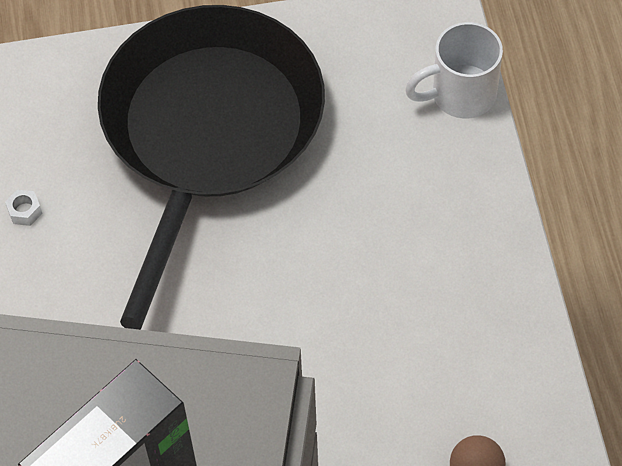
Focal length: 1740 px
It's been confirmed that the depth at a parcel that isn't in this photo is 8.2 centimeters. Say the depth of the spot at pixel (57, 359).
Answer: 119.3 centimeters
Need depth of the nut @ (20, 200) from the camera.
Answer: 181.8 centimeters
